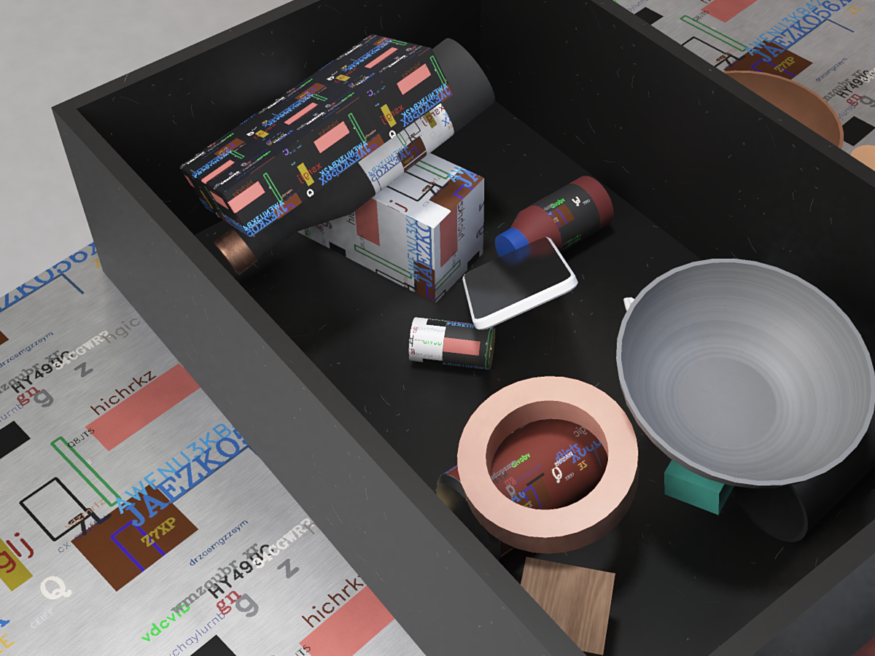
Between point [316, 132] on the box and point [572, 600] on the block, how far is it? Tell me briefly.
Around 0.343 m.
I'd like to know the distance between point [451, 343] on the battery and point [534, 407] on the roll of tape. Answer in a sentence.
The distance is about 0.139 m.
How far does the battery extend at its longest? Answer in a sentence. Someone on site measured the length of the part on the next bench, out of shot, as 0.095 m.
I make the battery about 0.062 m.
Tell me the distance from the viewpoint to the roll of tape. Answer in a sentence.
I'd estimate 0.795 m.
